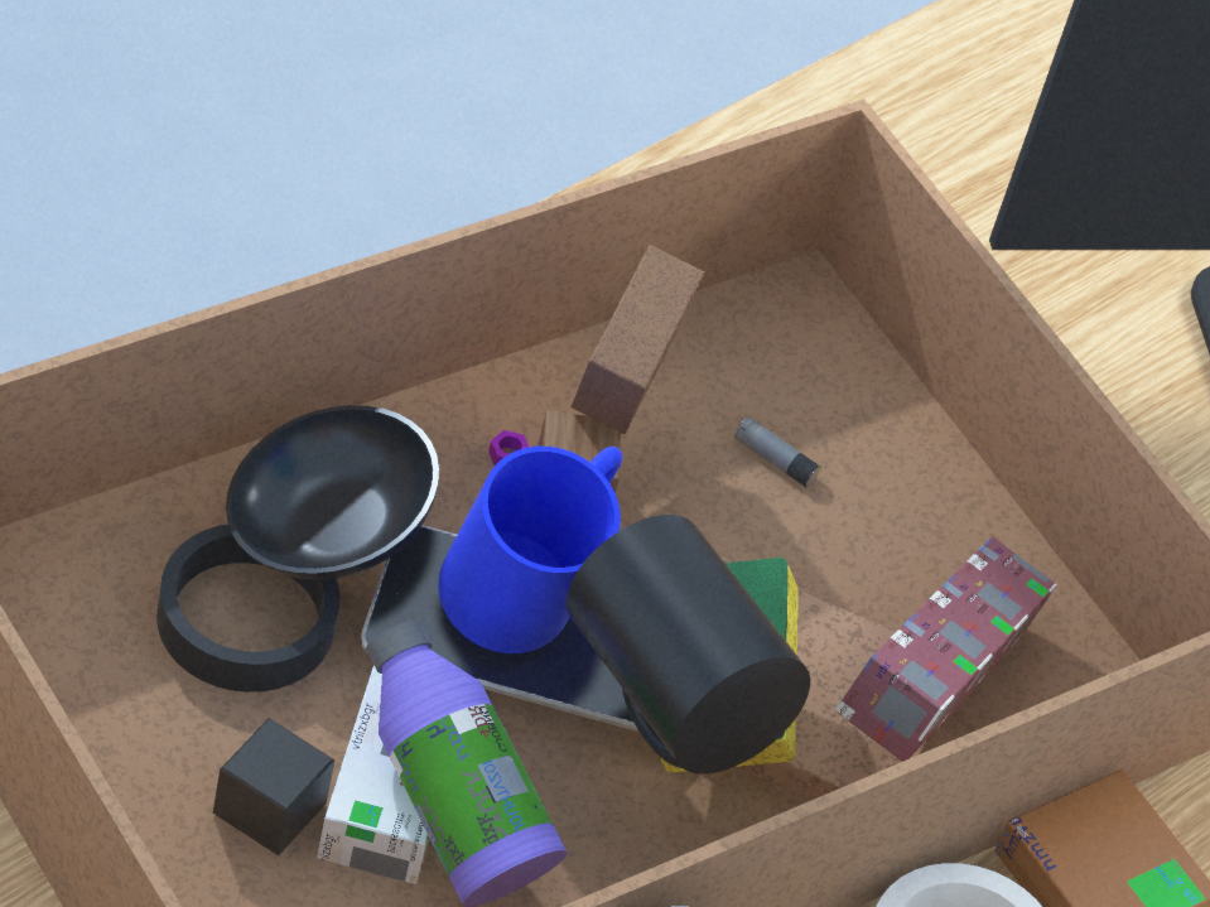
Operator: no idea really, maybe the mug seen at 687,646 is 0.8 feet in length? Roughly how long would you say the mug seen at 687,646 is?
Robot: Roughly 0.4 feet
